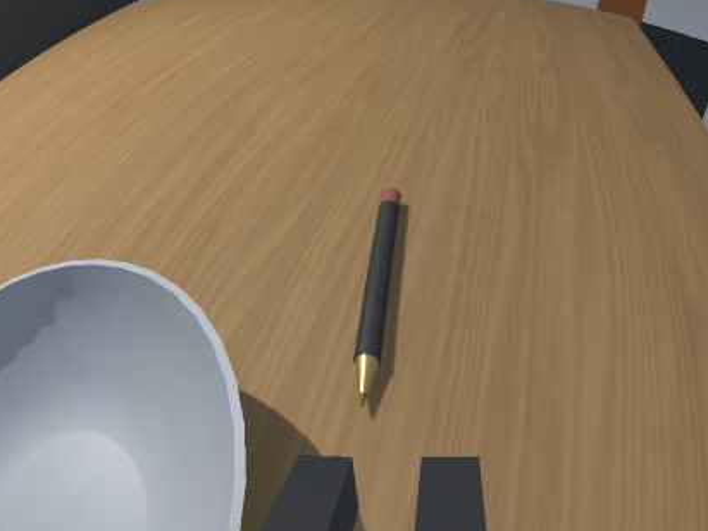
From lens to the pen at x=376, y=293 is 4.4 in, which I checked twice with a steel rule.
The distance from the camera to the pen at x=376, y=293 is 4.4 in.
